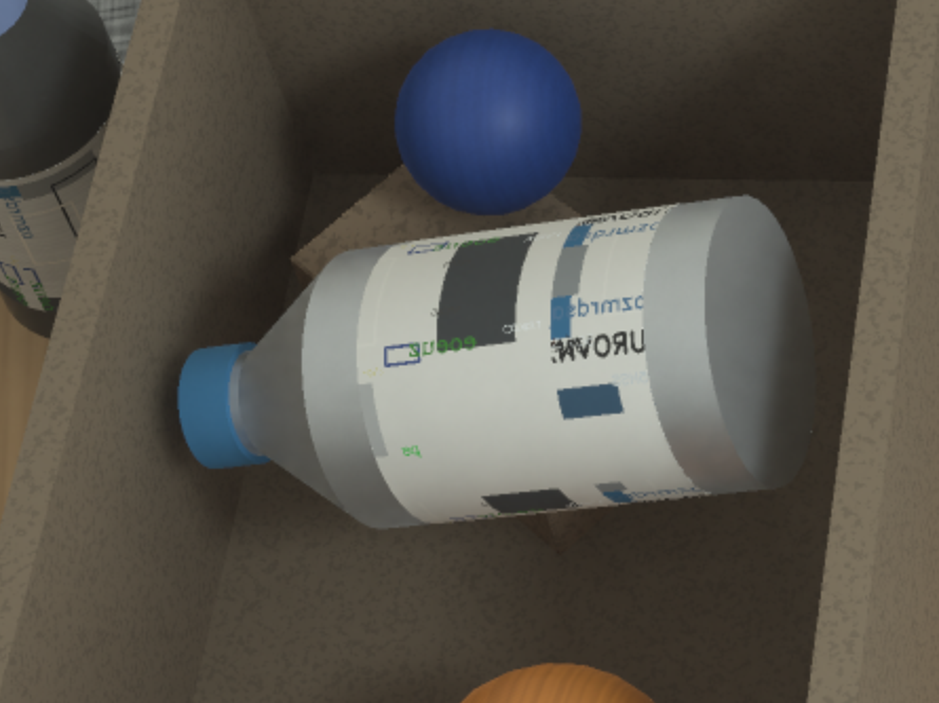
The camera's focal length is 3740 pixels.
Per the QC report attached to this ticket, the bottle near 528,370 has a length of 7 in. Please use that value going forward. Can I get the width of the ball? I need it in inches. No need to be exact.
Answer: 2 in
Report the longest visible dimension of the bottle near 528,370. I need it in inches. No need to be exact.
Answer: 7 in
